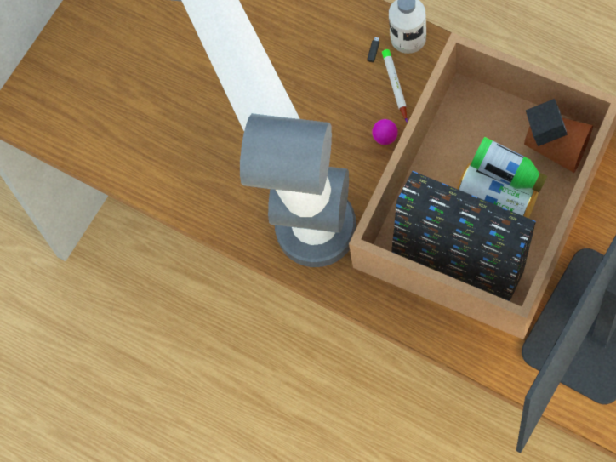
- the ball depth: 9 ft
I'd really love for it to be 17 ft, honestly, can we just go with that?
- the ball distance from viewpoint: 9 ft
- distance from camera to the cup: 9 ft
